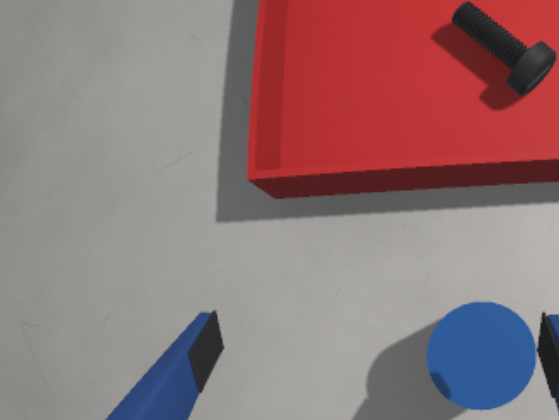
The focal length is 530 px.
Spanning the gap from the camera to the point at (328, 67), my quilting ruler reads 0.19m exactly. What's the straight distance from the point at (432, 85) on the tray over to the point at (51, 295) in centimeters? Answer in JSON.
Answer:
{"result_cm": 17.4}
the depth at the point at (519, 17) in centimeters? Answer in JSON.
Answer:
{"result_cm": 17.1}
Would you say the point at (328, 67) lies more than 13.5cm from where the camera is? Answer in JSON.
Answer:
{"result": true}
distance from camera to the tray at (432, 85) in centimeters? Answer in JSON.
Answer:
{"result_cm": 17.6}
